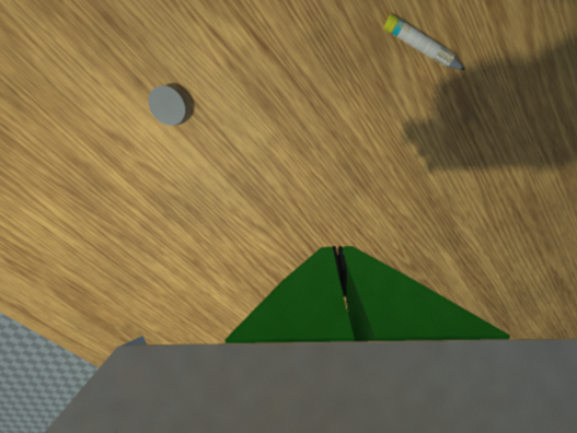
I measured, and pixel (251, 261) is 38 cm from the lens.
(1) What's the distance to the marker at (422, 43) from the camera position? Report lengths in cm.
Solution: 25.7 cm from the camera.
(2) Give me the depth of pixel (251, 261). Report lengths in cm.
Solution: It's 38 cm away.
